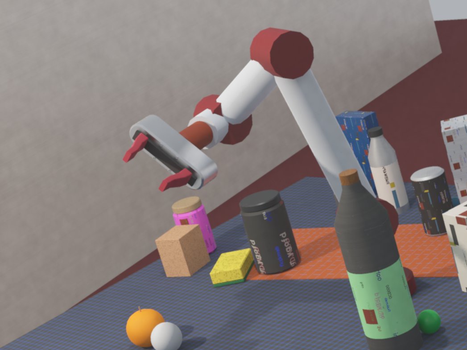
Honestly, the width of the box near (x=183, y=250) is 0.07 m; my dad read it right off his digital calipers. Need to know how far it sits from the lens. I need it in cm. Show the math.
True size ~ 7.0 cm (given)
Opposite edges: (160, 258), (205, 244)
Apparent size = sqrt((205 - 160)**2 + (258 - 244)**2) = 47 px
Focal length ~ 1440 px
Distance from the camera = focal length * true size / apparent size = 1440 * 7.0 / 47 = 214.5 cm
